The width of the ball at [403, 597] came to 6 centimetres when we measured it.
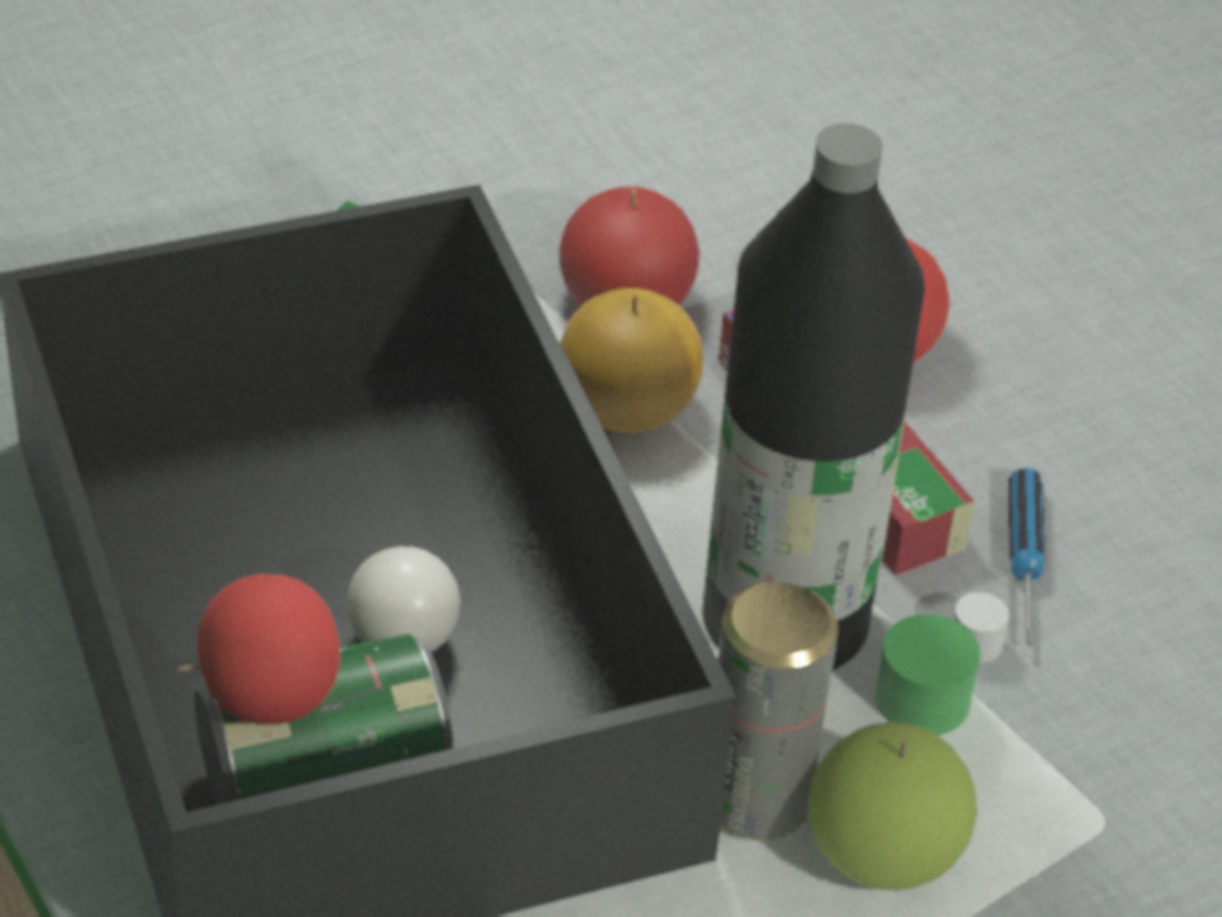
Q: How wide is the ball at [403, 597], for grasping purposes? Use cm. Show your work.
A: Real size = 6.0 cm (from the question)
No estimate is needed, so the answer is 6.0 cm.
